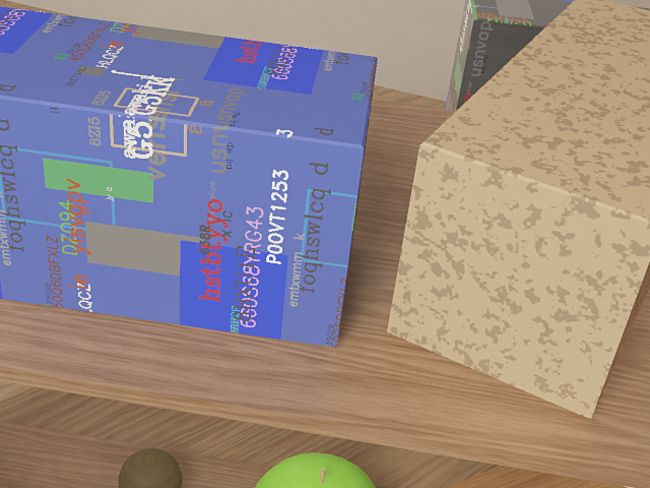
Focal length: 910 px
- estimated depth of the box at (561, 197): 25 centimetres
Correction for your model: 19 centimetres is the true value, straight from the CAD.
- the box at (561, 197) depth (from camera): 19 centimetres
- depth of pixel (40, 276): 22 centimetres
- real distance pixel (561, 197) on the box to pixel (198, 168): 8 centimetres
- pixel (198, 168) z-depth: 20 centimetres
